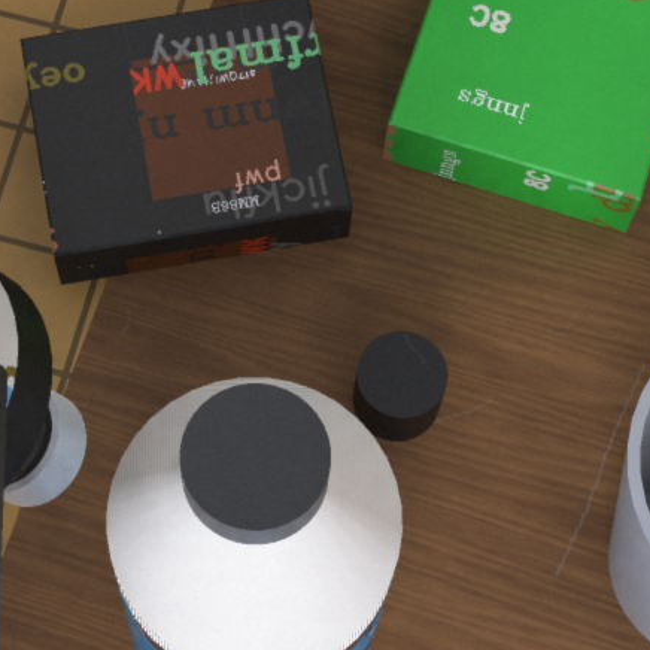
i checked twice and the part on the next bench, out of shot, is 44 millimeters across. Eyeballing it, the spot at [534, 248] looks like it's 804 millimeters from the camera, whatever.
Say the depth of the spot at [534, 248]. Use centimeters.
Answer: It's roughly 62.9 cm from the lens.
